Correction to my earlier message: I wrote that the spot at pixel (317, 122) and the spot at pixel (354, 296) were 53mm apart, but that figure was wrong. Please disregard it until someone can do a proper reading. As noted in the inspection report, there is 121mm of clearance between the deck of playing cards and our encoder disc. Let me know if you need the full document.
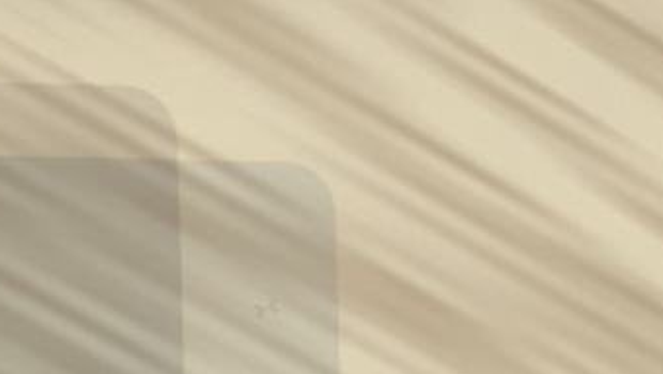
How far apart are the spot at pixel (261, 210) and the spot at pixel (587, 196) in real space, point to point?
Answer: 44mm
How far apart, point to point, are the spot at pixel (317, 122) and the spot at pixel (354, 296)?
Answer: 23mm
